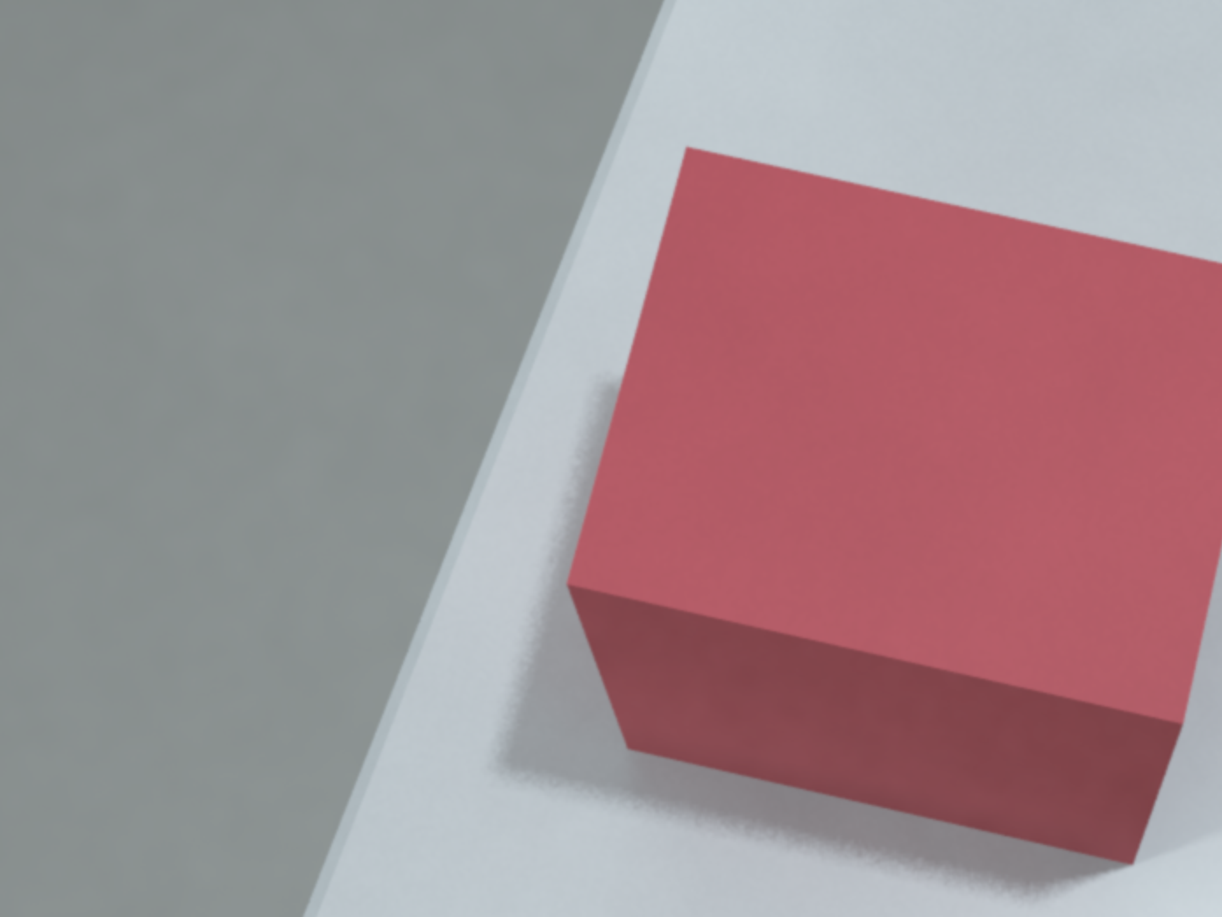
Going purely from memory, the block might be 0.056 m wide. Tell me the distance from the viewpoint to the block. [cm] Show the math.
Actual size ≈ 6.3 cm
Edges: (606, 437), (1216, 572)
Size in pixels = √((1216 - 606)² + (572 - 437)²) = 625 px
Focal length ≈ 3220 px
Distance from the camera = focal length × actual size / size in pixels = 3220 × 6.3 / 625 = 32.5 cm
